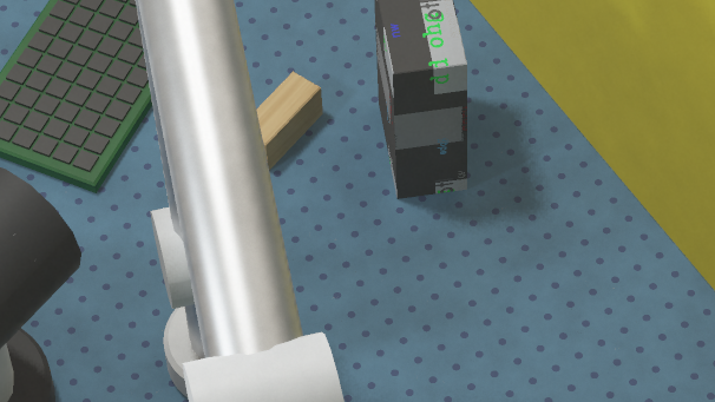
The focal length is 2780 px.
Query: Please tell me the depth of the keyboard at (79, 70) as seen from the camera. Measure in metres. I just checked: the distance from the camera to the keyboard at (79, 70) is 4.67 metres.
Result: 4.67
